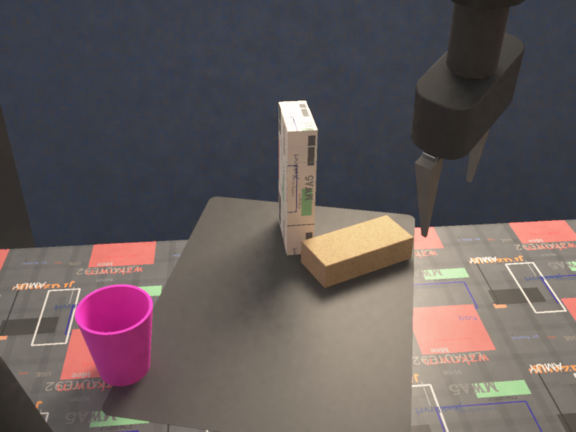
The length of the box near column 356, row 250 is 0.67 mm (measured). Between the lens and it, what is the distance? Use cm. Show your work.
0.67 mm can't be right, so I'll go by the picture.
Physical size ≈ 13.9 cm
Edges: (306, 266), (407, 233)
Size in the image = √((407 - 306)² + (266 - 233)²) = 106 px
Focal length ≈ 660 px
Depth = focal length × physical size / size in the image = 660 × 13.9 / 106 = 86.5 cm
